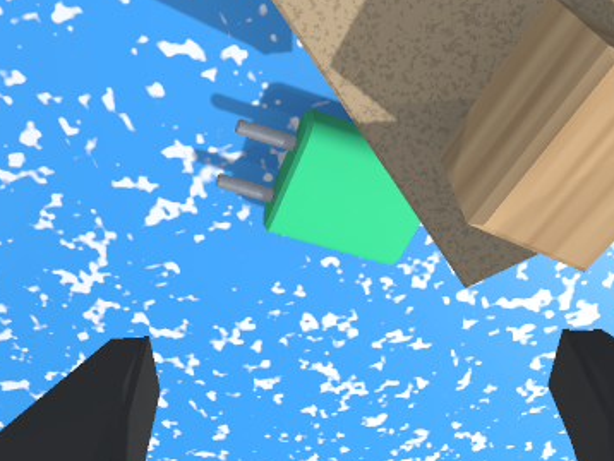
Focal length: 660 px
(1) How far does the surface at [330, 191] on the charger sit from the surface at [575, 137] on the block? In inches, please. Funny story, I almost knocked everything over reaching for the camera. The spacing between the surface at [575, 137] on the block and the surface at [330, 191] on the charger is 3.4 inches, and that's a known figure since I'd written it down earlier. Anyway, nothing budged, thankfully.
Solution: 3.4
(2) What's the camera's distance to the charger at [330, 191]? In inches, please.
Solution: 5.8
